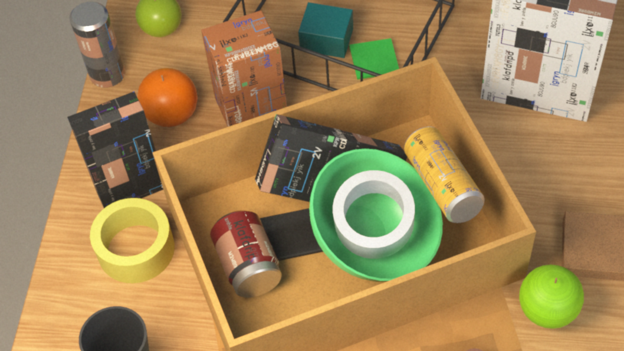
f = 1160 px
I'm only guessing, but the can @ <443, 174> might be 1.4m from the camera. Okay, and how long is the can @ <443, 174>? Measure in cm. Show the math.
Distance from the camera: about 146.4 cm
Endpoints: (414, 131), (472, 218)
Size in the image = sqrt((472 - 414)^2 + (218 - 131)^2) = 105 px
Actual size = distance from the camera * size in the image / focal length = 146.4 * 105 / 1160 = 13.3 cm
